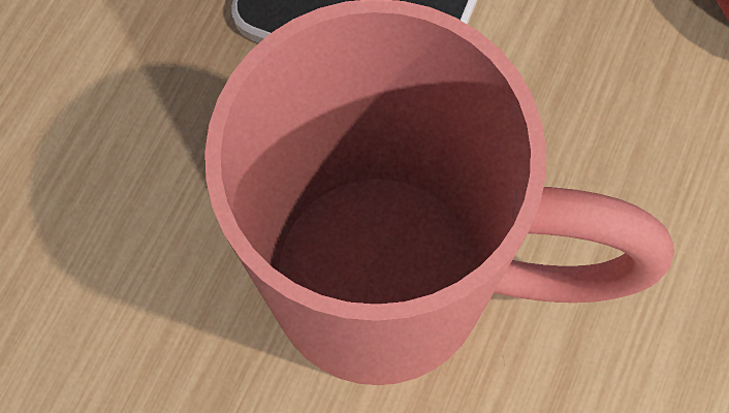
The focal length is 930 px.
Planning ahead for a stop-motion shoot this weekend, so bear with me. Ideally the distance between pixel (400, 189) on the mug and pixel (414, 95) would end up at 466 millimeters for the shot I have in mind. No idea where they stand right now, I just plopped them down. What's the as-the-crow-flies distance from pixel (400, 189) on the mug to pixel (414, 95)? My estimate is 67 millimeters.
